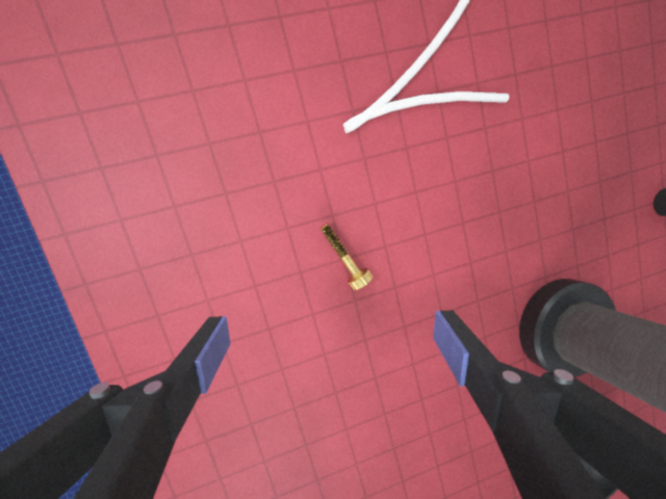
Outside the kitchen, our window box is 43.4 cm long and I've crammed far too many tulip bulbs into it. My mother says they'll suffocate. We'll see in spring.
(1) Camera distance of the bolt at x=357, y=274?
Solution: About 23.5 cm
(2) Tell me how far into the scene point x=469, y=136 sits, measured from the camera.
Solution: About 25.3 cm
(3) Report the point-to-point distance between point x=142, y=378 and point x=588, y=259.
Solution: About 39.9 cm
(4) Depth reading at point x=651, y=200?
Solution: About 29.8 cm
